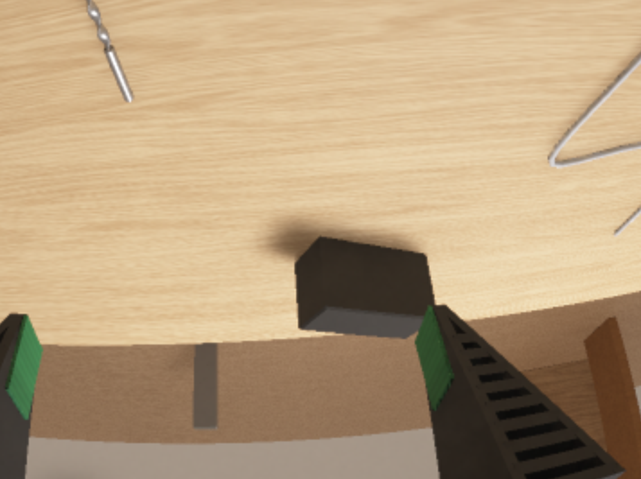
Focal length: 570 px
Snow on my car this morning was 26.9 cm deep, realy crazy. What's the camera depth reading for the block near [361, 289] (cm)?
about 32.2 cm
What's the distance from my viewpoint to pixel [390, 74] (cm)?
about 22.2 cm
